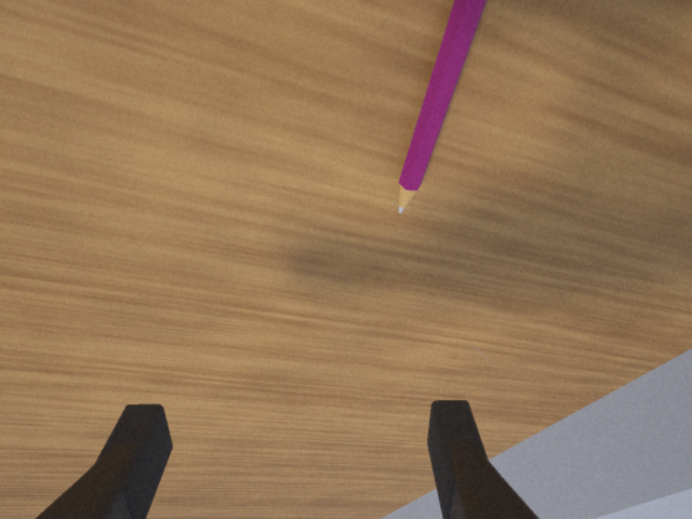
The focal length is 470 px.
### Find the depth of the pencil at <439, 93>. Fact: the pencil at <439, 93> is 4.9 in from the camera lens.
4.9 in

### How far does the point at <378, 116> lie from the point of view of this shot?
5.4 in

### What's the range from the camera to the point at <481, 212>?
6.7 in

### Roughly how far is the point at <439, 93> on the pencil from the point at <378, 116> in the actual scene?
0.8 in

